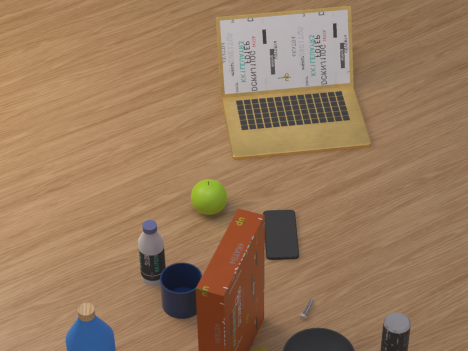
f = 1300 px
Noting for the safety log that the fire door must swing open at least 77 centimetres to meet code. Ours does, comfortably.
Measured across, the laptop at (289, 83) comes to 33 centimetres.
